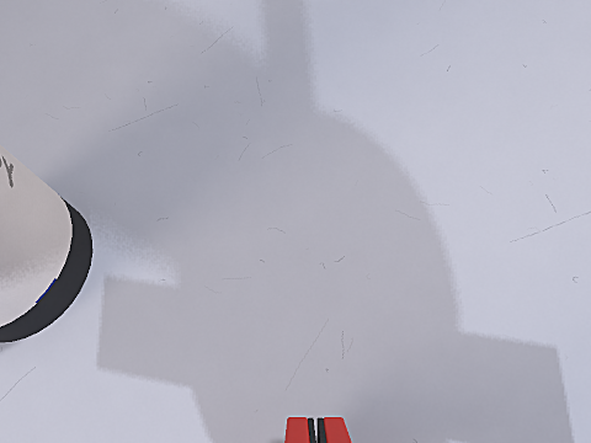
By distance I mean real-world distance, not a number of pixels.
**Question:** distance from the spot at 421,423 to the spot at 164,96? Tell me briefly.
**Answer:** About 16.6 centimeters apart.

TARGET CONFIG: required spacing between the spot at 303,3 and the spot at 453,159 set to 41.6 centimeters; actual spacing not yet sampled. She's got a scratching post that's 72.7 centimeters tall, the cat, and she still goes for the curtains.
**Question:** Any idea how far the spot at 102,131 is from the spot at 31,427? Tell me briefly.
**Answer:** I get 12.2 centimeters.

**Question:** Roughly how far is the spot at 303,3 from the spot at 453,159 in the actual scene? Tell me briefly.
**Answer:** About 10.6 centimeters apart.

